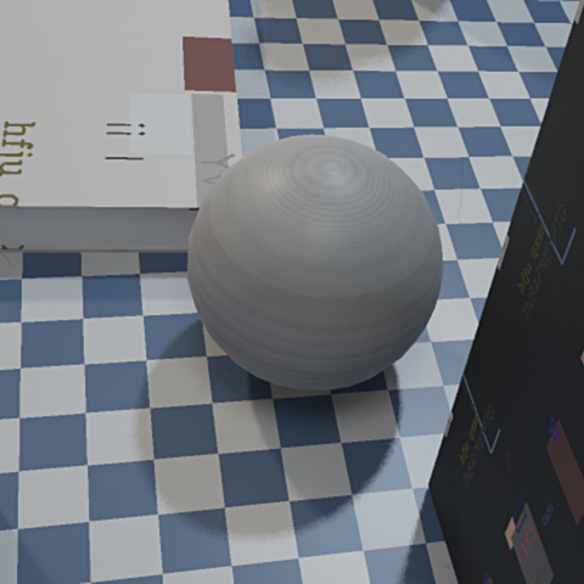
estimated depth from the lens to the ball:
0.22 m
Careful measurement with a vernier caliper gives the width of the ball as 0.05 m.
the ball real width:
0.05 m
